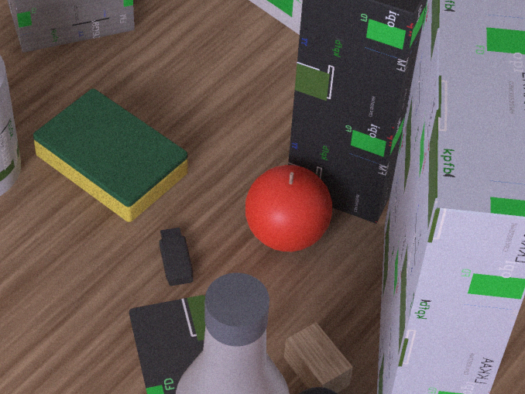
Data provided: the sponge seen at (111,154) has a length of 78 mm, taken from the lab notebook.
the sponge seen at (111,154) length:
78 mm
